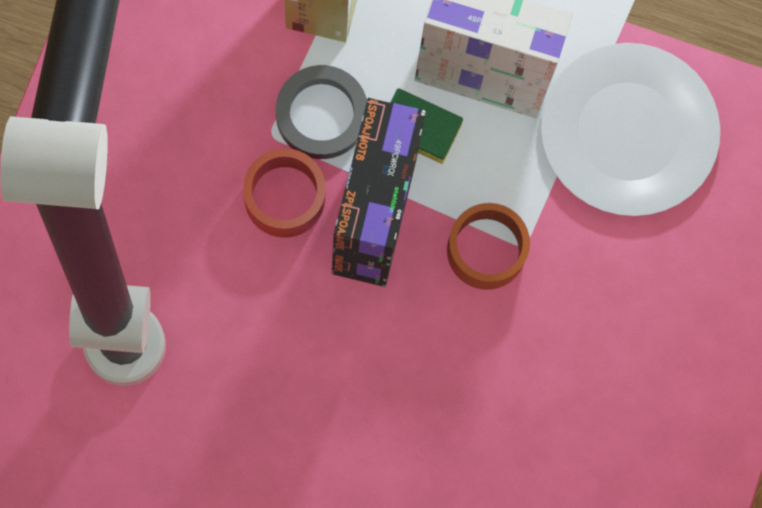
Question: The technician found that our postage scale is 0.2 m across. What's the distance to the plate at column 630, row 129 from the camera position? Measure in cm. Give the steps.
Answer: Actual size ~ 21.0 cm
Opposite edges: (567, 66), (693, 191)
Size in the image = sqrt((693 - 567)**2 + (191 - 66)**2) = 177 px
Focal length ~ 2030 px
Depth = focal length * actual size / size in the image = 2030 * 21.0 / 177 = 240.8 cm
